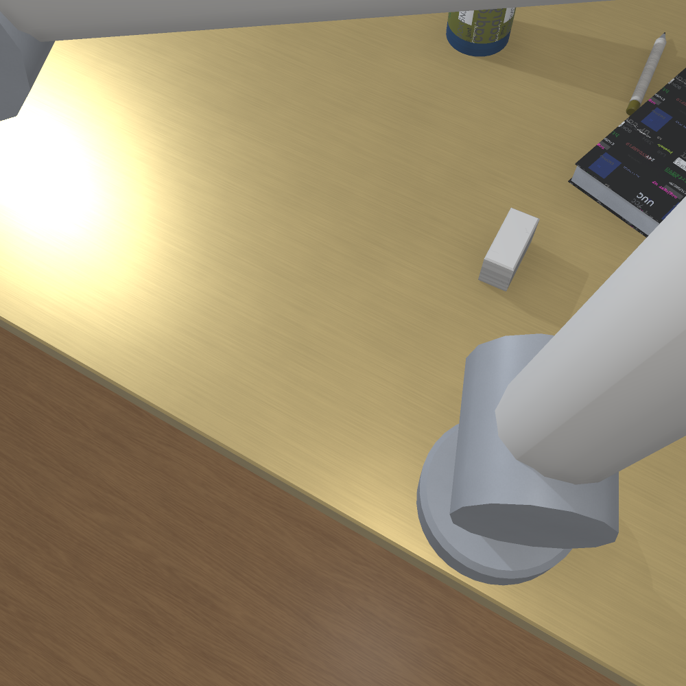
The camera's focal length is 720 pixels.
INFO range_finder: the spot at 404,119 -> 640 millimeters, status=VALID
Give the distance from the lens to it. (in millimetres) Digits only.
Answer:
640
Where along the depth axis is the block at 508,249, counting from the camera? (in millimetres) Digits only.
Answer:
538
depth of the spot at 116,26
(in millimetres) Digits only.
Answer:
214
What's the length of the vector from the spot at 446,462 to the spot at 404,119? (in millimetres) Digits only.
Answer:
330
